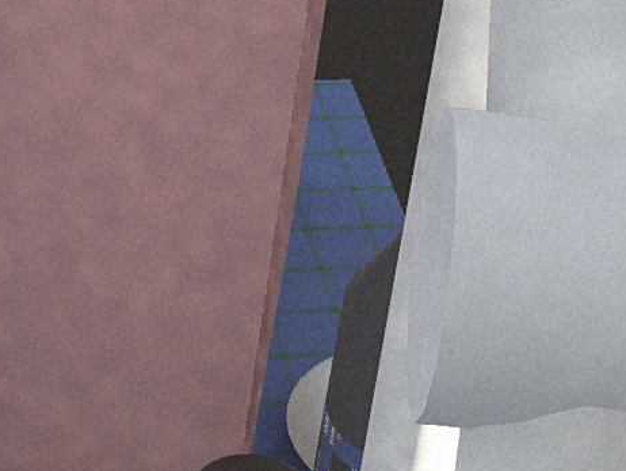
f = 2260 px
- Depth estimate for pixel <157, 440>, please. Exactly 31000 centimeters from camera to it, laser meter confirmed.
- I think there's been a mix-up: it looks like 135.1 centimeters, not 31000 centimeters.
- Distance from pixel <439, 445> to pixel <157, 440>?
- 36.4 centimeters.
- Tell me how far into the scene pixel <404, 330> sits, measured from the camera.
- 100.9 centimeters.
